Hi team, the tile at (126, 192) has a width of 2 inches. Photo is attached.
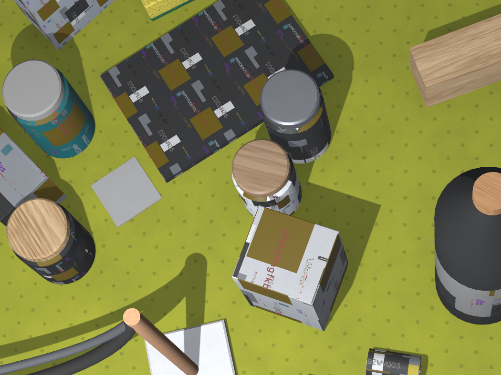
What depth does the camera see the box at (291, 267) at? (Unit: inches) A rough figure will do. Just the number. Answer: 43
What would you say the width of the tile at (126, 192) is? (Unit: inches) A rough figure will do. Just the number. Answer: 2
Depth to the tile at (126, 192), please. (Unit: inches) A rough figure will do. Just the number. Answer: 50
